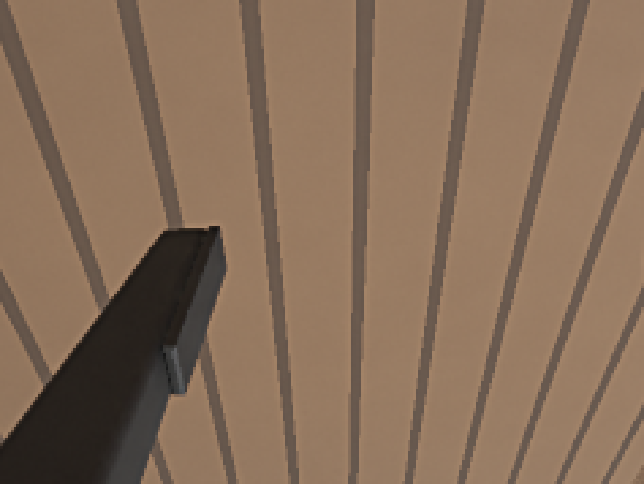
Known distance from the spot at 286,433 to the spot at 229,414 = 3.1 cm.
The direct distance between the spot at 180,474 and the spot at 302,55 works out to 24 cm.
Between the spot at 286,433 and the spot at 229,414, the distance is 3.1 cm.
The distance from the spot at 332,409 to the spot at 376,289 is 8.4 cm.
